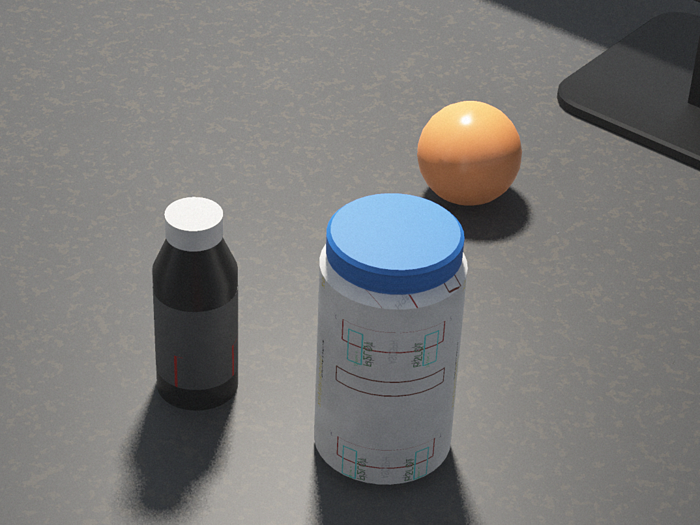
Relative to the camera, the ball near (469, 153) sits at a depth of 107 cm.
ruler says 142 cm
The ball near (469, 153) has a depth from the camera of 142 cm.
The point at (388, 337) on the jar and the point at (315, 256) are 30.6 cm apart.
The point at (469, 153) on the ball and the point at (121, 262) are 29.5 cm apart.
